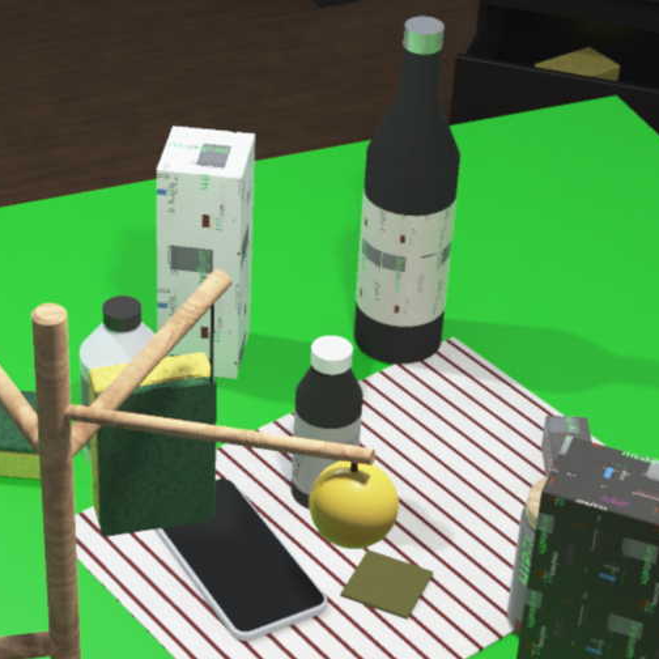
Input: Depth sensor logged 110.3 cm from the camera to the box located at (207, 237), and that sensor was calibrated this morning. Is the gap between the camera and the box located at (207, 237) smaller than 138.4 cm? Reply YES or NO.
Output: YES
